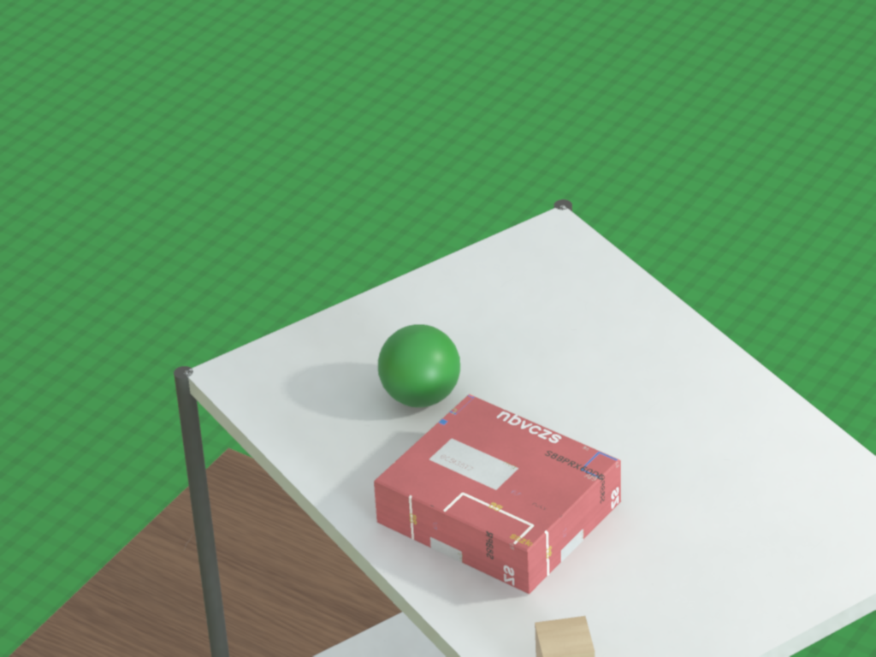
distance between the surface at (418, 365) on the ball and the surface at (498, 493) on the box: 0.09m.
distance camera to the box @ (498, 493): 1.3m.
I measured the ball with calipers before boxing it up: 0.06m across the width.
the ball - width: 0.06m.
